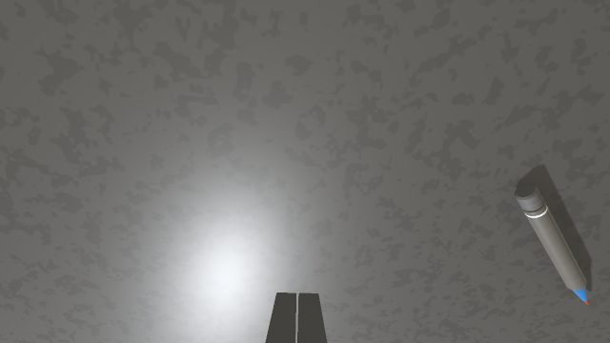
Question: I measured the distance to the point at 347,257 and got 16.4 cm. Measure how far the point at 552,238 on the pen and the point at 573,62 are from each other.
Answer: 6.9 cm

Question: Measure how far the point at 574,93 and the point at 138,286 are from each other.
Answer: 19 cm

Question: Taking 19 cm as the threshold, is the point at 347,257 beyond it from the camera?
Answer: No

